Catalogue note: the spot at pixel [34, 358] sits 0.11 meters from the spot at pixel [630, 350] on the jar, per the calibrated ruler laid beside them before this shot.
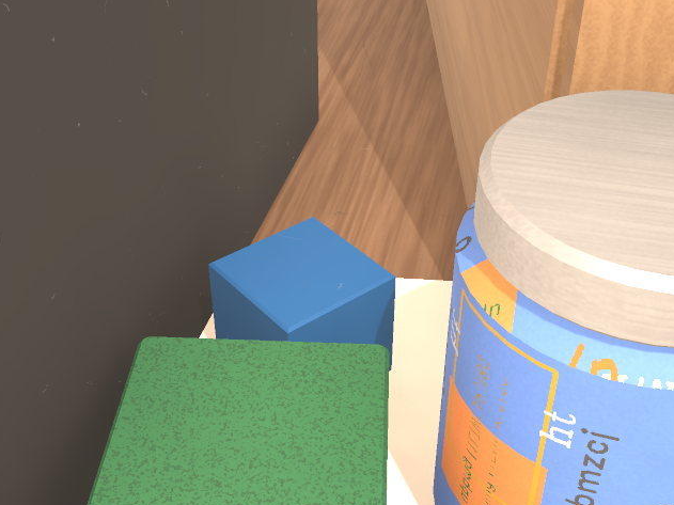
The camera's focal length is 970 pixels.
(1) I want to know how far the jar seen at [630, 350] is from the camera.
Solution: roughly 0.157 meters
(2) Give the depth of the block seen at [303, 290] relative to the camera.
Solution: roughly 0.242 meters
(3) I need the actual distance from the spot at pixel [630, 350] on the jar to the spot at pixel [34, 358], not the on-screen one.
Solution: 0.11 meters
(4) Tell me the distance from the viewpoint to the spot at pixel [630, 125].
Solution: roughly 0.184 meters
